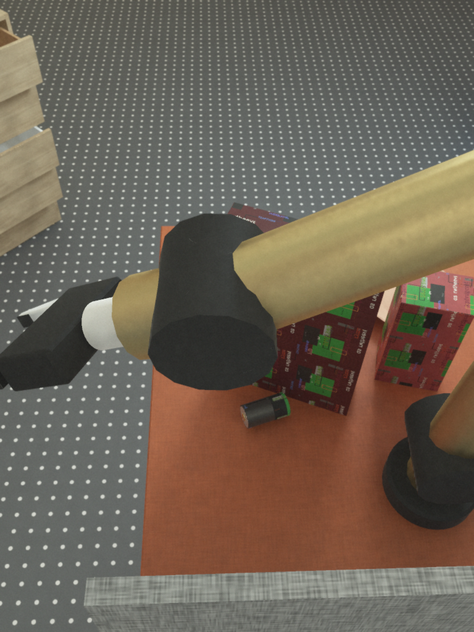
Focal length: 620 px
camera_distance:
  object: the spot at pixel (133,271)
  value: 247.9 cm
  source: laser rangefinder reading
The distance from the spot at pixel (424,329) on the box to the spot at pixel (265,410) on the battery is 26 cm.
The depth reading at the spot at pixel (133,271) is 247.9 cm.
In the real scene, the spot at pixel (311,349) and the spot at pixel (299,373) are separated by 6.6 cm, point to point.
